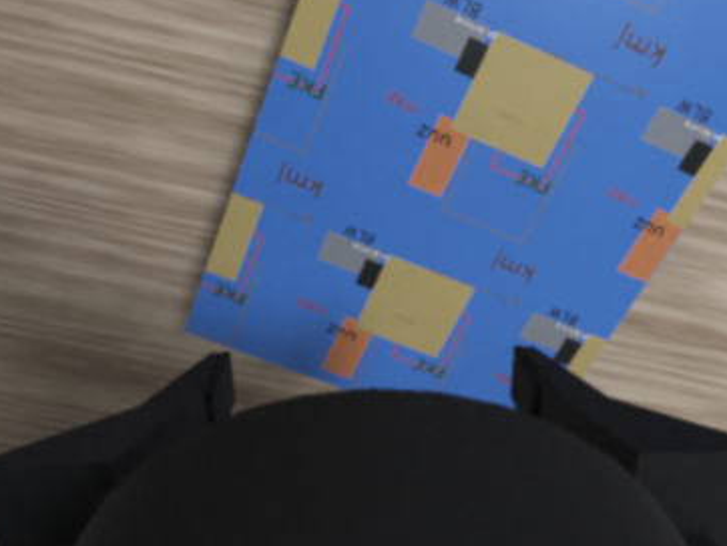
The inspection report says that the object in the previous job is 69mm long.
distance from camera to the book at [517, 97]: 187mm.
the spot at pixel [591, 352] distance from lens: 231mm.
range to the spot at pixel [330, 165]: 199mm.
